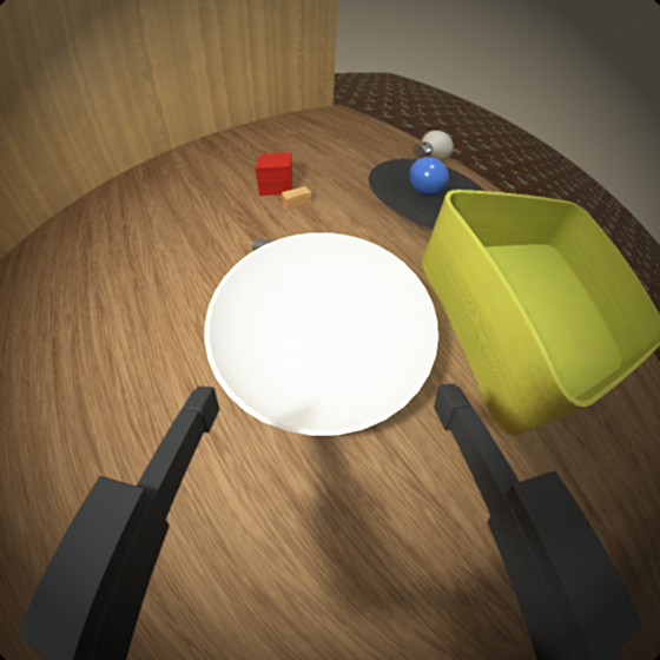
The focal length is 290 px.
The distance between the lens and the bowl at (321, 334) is 24.9 cm.
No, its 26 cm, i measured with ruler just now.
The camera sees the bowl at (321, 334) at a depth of 26 cm.
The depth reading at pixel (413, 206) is 36.7 cm.
